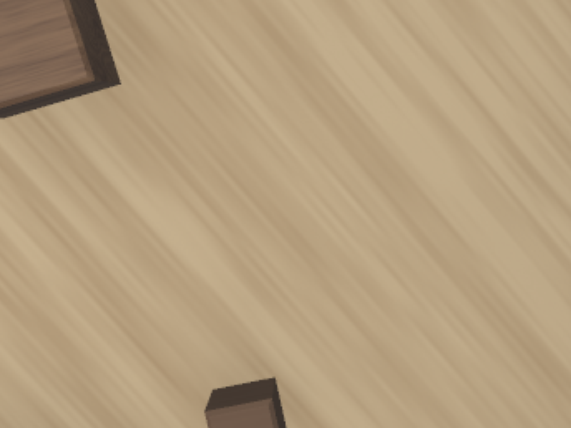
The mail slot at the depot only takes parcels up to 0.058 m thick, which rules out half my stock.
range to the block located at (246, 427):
0.225 m
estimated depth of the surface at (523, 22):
0.225 m
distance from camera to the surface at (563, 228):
0.233 m
